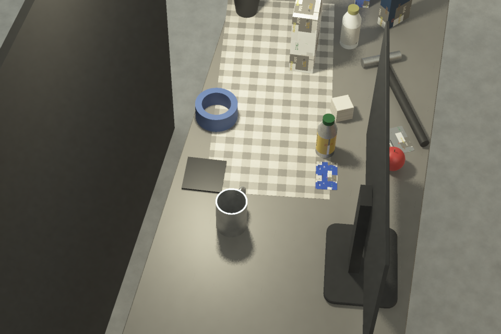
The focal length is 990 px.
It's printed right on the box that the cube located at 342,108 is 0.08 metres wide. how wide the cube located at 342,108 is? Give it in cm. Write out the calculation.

Physical span = 8.0 cm (given)
So the width is 8.0 cm.
